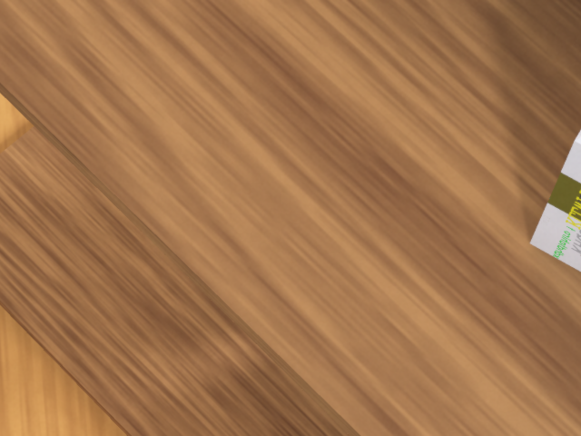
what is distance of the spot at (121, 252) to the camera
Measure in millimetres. 721 mm
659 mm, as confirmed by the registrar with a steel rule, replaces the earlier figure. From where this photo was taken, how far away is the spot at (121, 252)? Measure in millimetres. 659 mm
